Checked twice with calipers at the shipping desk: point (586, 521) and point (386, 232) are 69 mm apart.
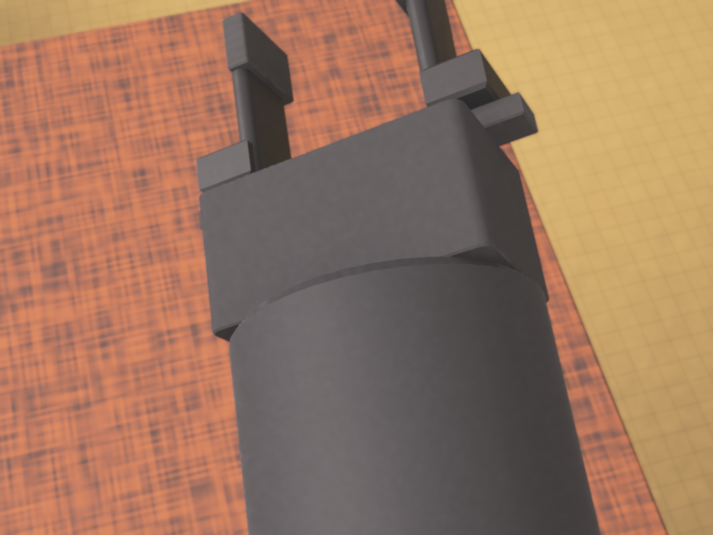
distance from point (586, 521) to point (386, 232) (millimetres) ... 69
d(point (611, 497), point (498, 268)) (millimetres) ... 290
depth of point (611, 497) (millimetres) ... 466
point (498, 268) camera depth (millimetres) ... 209
